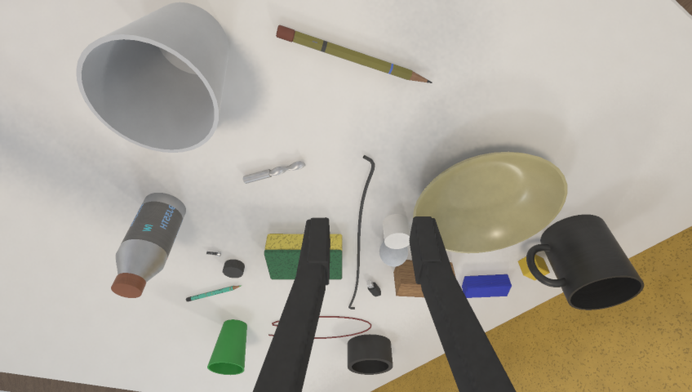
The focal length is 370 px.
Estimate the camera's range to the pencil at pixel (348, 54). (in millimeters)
Roughly 318 mm from the viewpoint.
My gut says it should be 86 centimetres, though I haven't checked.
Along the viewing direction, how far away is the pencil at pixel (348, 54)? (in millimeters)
Around 318 mm.
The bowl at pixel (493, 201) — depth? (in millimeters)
The camera is 460 mm from the bowl at pixel (493, 201).
